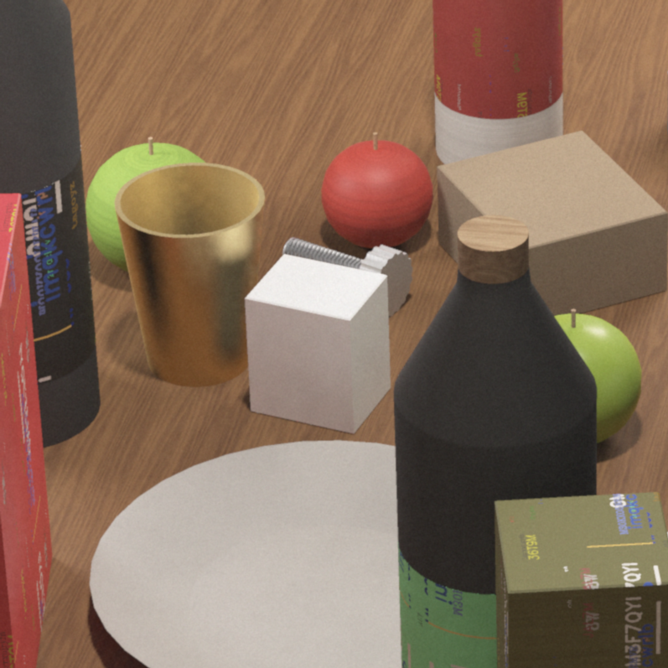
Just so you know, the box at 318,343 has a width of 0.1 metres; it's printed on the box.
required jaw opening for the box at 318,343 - 0.1 metres
